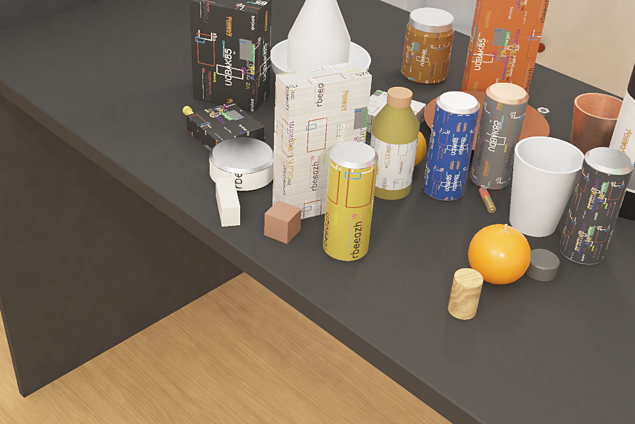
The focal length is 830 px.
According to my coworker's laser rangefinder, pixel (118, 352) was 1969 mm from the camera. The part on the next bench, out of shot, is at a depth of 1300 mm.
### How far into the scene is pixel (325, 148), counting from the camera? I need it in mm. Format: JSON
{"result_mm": 966}

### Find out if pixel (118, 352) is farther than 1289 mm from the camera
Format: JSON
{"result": true}

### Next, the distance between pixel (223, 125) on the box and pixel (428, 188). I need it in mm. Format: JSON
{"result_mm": 295}

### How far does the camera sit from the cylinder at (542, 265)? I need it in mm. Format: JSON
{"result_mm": 933}

